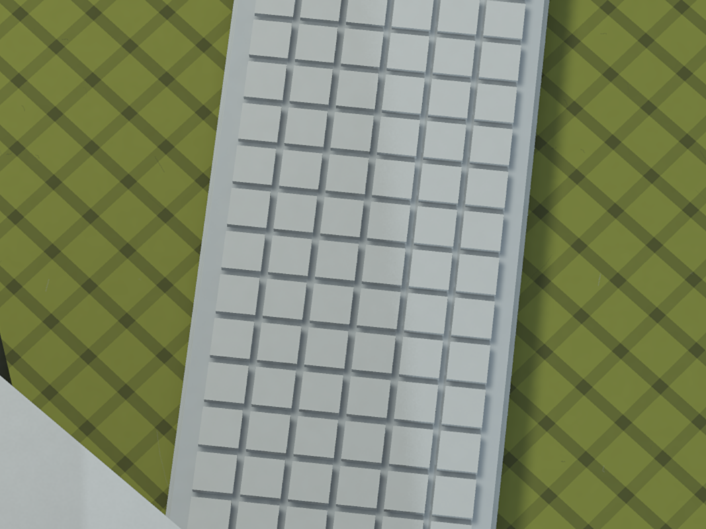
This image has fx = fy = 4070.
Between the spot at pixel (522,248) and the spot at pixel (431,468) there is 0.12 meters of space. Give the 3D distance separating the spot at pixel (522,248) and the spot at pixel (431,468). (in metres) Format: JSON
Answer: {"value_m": 0.12}
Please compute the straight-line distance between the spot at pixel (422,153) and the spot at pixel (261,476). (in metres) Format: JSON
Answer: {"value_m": 0.18}
